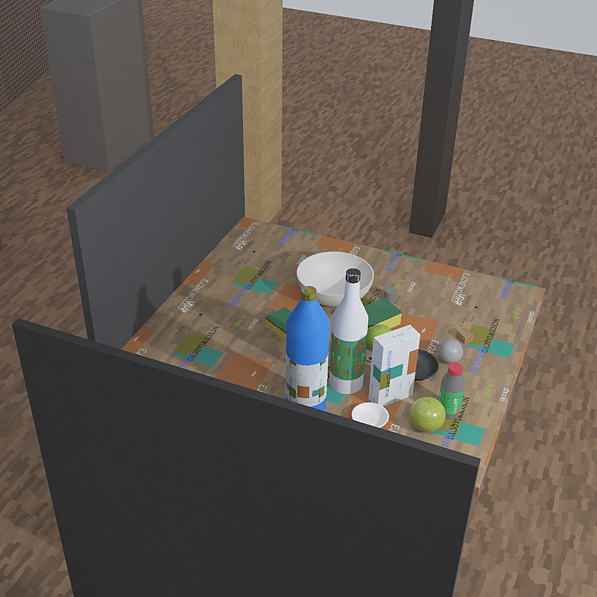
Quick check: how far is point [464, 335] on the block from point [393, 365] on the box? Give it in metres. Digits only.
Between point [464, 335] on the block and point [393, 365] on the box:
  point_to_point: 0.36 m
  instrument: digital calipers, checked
0.36
